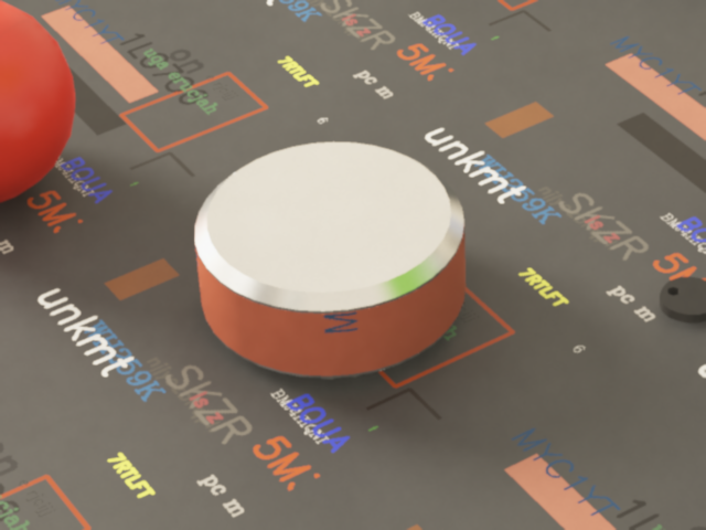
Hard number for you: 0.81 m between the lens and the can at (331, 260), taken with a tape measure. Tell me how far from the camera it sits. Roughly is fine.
0.81 m
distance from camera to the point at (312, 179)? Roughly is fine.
0.84 m
